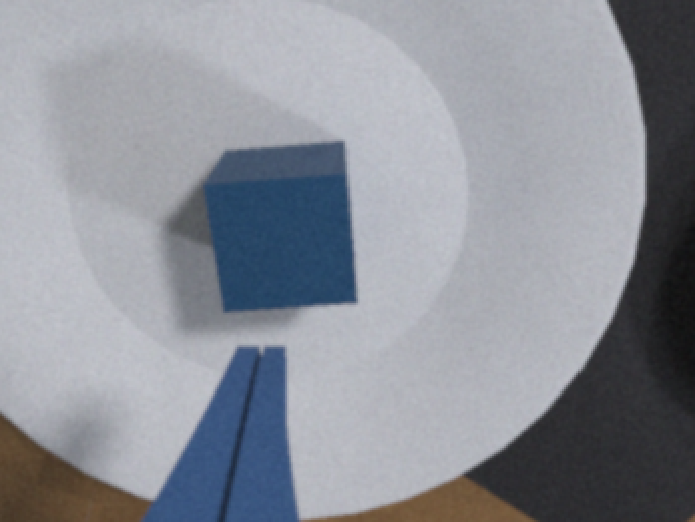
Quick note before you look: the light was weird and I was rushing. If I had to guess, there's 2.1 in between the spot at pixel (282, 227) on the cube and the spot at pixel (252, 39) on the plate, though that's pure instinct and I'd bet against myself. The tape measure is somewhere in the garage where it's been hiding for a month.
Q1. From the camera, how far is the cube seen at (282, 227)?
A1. 7.9 in

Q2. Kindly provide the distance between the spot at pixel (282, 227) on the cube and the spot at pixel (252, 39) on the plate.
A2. 2.6 in

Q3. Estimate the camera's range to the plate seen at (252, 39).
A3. 8.6 in

